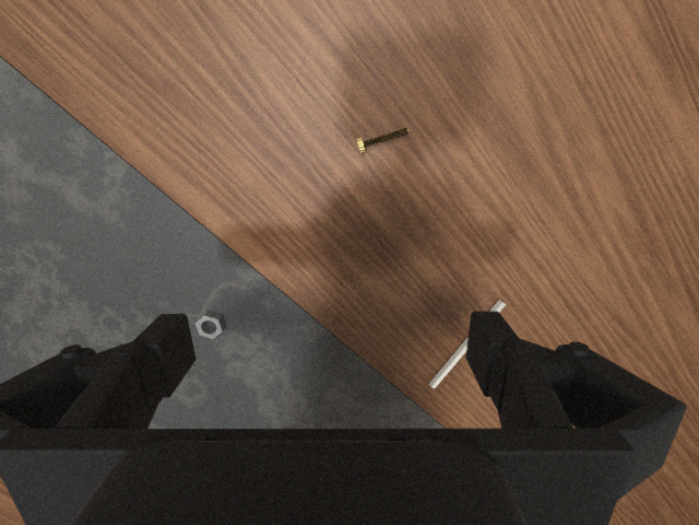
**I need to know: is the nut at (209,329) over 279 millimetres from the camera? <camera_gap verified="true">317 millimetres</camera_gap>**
Yes

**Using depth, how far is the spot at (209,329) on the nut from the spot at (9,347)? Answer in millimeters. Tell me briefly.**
I get 195 millimetres.

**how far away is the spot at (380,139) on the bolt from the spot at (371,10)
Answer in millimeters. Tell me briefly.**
I get 83 millimetres.

